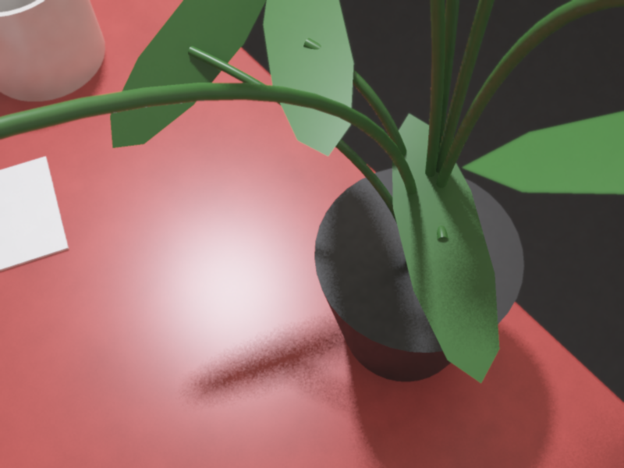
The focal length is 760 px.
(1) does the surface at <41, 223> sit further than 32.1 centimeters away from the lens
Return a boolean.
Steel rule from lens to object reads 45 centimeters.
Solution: true
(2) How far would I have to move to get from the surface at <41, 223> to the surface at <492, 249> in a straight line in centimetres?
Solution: I get 26.5 centimeters.
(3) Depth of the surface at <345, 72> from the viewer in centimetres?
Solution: It's 25.9 centimeters away.
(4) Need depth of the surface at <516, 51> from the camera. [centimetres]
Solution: It's 18.8 centimeters away.
